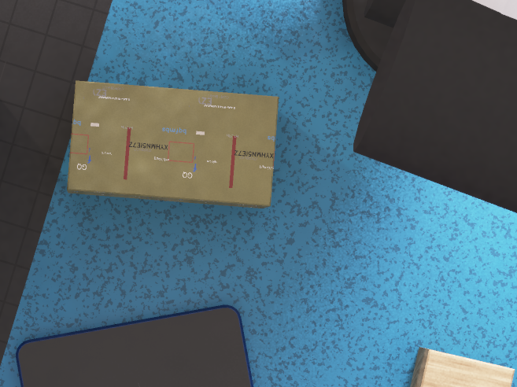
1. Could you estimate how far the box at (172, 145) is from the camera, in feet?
5.6 ft.
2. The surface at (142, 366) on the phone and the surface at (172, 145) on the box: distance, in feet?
0.5 ft.
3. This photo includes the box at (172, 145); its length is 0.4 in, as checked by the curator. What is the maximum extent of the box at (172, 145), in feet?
Roughly 0.4 ft. The 0.4 in figure must have the wrong number or unit.
